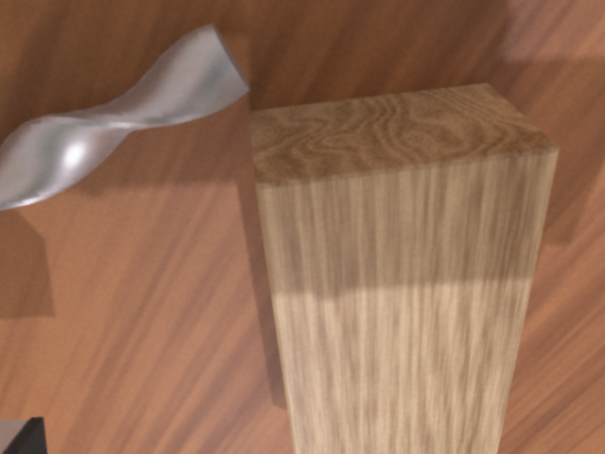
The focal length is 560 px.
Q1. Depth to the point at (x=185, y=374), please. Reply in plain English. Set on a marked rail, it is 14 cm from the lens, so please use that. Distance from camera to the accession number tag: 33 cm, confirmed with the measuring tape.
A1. It's 14 cm, as stated.

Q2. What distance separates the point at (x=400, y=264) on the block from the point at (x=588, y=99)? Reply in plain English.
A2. It comes to 5.4 cm.

